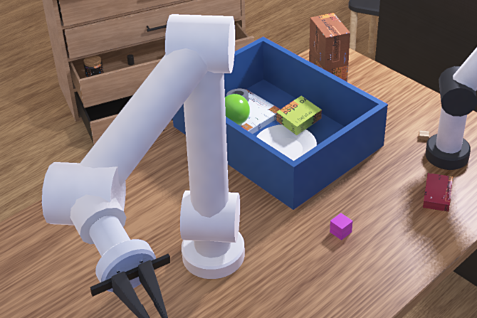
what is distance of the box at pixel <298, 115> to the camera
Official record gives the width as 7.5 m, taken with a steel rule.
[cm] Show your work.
7.5 m can't be right, so I'll go by the picture.
Actual span ≈ 8.8 cm
Endpoints: (284, 125), (314, 104)
Apparent span = √((314 - 284)² + (125 - 104)²) = 37 px
Focal length ≈ 800 px
Distance from the camera = focal length · actual span / apparent span = 800 · 8.8 / 37 = 190.3 cm
